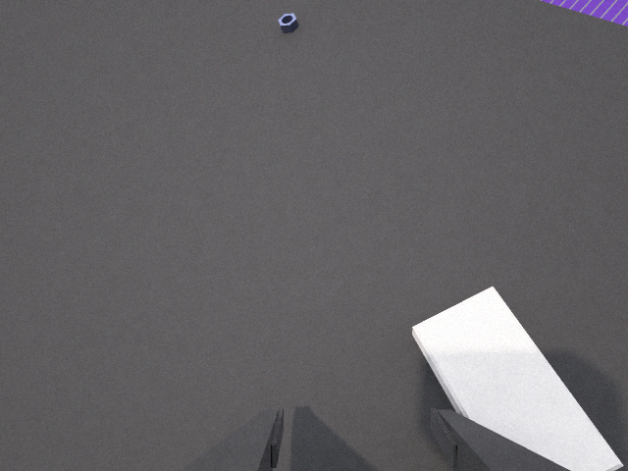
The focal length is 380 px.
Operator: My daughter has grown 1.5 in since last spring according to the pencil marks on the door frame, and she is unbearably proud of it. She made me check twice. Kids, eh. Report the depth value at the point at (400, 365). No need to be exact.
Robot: about 5 in
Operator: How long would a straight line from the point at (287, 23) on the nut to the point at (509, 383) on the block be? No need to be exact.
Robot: about 8 in
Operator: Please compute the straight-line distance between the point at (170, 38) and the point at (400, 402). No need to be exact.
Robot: about 10 in
